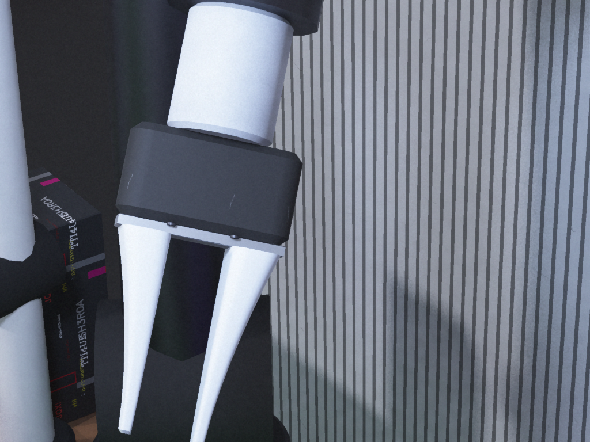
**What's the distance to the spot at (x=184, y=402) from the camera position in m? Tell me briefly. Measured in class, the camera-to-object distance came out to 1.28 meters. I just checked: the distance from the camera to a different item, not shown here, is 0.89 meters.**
From what you told me, 1.28 meters.

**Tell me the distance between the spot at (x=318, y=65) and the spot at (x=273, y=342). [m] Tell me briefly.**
0.32 meters

